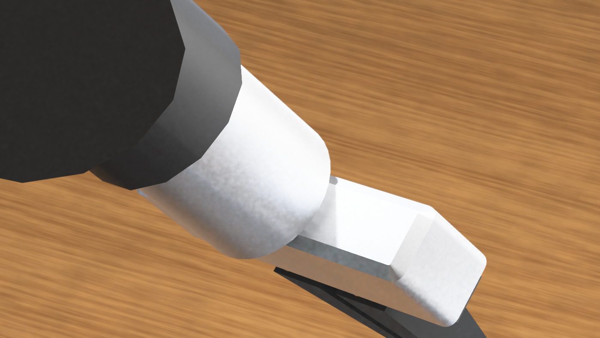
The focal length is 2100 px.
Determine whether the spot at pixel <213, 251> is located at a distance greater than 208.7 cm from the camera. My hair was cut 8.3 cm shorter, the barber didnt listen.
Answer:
Yep
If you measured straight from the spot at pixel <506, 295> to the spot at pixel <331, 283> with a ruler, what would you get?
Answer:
About 200.2 cm
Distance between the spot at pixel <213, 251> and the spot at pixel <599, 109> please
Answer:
About 63.1 cm
